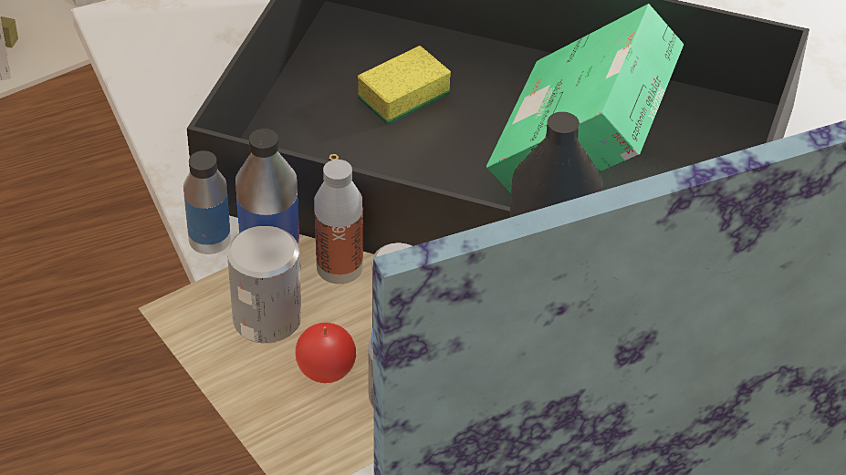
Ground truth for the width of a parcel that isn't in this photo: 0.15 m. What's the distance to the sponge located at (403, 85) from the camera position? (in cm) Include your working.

True size ≈ 6.9 cm
Opposite edges: (391, 59), (416, 109)
Size in pixels = √((416 - 391)² + (109 - 59)²) = 56 px
Focal length ≈ 1880 px
Depth = focal length · true size / size in pixels = 1880 · 6.9 / 56 = 231.6 cm
